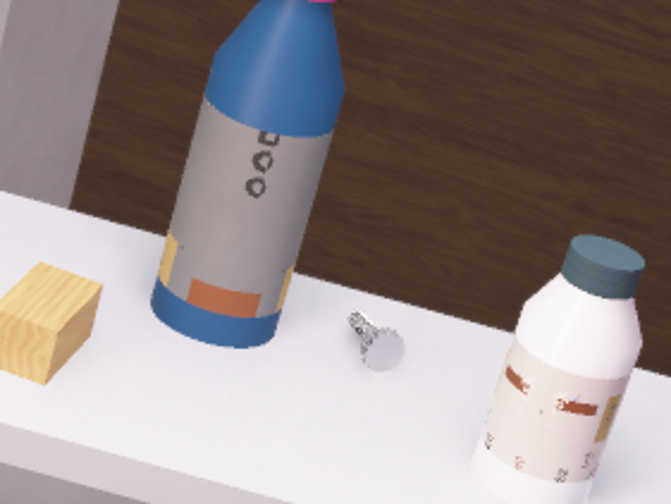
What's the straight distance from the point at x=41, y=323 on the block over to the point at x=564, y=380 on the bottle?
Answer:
205 millimeters
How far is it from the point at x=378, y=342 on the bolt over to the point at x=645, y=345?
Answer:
2842 millimeters
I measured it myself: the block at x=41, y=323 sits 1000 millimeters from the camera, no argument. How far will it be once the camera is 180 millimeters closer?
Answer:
820 millimeters
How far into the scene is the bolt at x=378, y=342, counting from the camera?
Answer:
1095 millimeters
